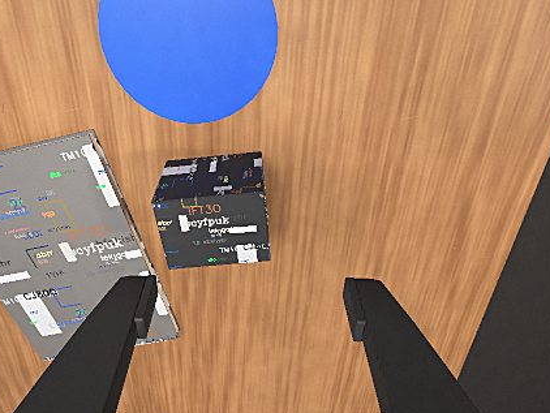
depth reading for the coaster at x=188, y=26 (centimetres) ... 25.2
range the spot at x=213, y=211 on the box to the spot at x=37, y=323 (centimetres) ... 20
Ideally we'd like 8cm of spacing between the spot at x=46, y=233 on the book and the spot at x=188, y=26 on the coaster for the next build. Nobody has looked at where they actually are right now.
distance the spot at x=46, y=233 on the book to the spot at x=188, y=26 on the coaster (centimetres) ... 16.7
